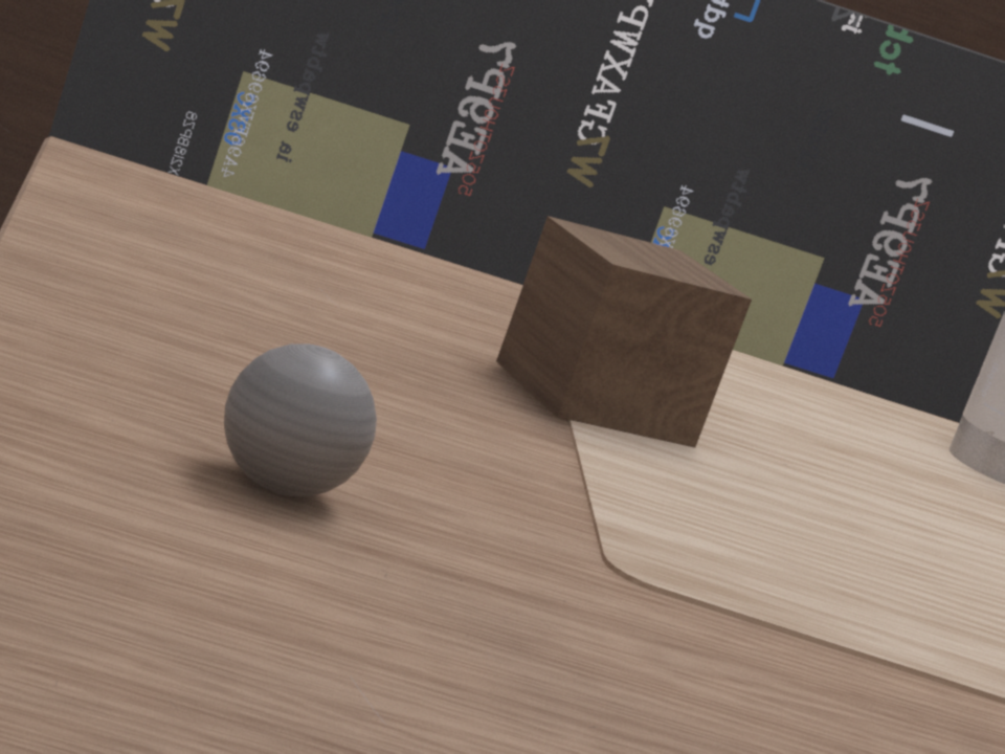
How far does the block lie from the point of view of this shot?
around 0.82 m
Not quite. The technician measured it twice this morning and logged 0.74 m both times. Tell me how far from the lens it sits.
0.74 m
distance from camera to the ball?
around 0.571 m
